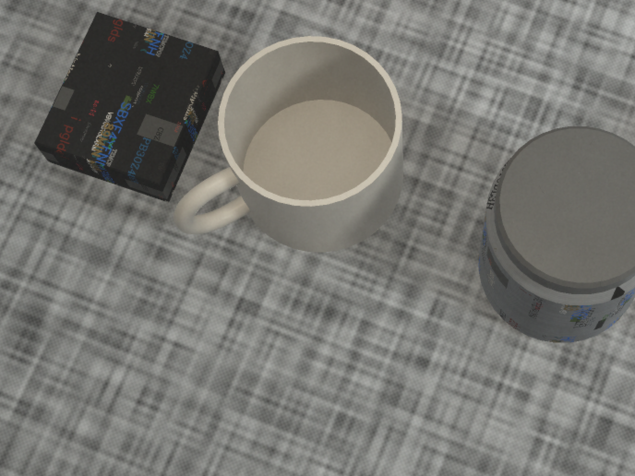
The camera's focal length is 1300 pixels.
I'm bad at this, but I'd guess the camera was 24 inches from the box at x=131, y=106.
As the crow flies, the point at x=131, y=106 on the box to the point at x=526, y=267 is 9.4 inches.
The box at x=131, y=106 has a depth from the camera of 27.3 inches.
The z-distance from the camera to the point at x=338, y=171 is 27.7 inches.
